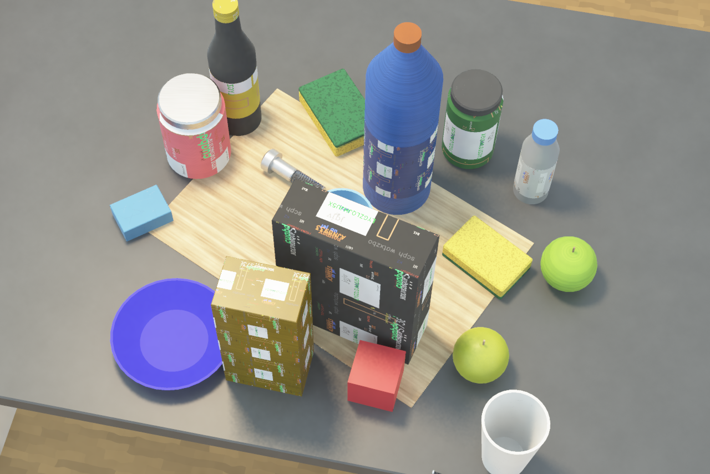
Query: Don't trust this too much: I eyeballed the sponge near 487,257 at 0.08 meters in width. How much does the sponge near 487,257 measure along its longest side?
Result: 0.1 meters
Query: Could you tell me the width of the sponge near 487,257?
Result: 0.07 meters
